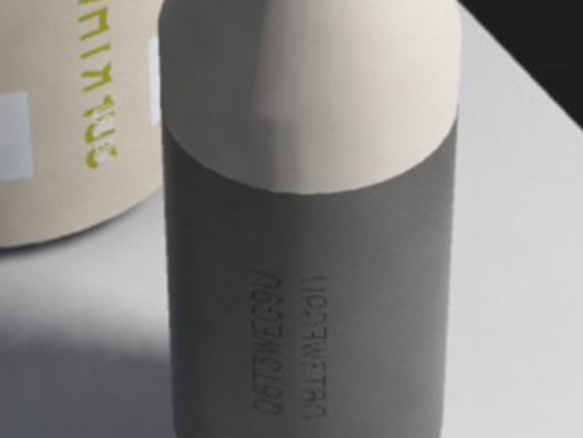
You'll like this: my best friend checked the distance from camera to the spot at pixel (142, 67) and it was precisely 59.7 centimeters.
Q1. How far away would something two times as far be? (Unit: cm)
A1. Going by the figure you gave, it's 119.4 centimeters.

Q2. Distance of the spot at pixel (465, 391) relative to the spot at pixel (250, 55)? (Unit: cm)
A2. Straight line: 13.4 centimeters.

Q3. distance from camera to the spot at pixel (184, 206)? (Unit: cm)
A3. 50.3 centimeters.

